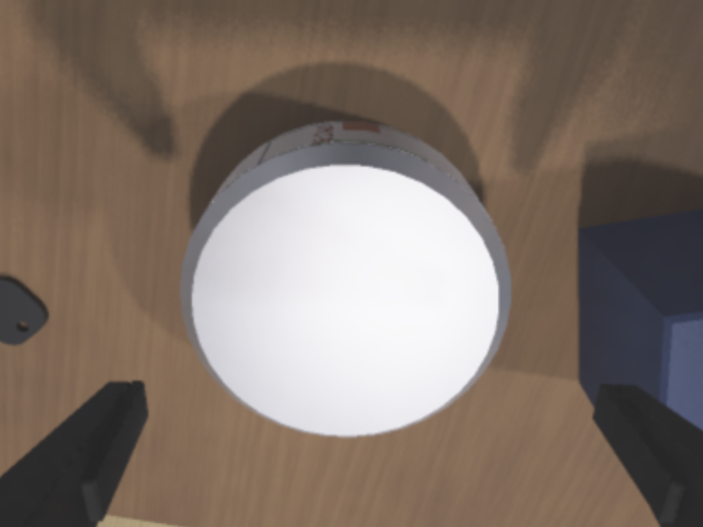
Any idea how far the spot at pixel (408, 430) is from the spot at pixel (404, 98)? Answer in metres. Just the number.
0.113
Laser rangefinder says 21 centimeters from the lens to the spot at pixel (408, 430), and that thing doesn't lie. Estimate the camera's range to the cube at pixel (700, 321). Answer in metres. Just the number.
0.128
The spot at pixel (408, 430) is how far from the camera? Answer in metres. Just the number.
0.21
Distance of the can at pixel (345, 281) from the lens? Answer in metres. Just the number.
0.147
